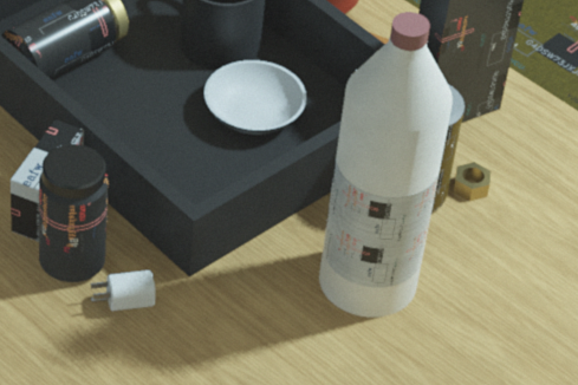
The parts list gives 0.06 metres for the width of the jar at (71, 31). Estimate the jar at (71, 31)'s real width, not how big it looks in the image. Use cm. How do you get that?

Actual size = 6.0 cm (from the question)
No estimate is needed, so the answer is 6.0 cm.
